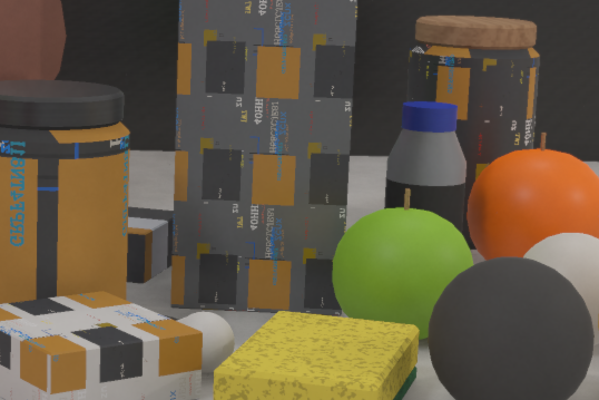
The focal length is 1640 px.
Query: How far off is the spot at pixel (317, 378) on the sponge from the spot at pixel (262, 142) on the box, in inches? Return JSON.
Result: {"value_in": 8.3}
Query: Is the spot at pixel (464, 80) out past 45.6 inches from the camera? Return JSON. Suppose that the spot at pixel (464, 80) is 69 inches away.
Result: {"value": true}
